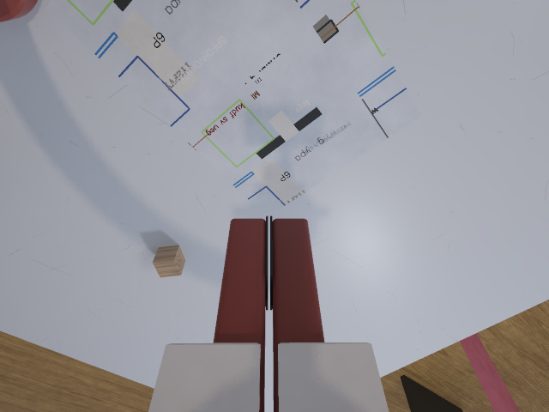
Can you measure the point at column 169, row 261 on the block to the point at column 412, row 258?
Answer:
0.33 meters.
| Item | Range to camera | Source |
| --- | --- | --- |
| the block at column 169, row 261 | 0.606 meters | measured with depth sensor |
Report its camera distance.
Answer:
0.606 meters.
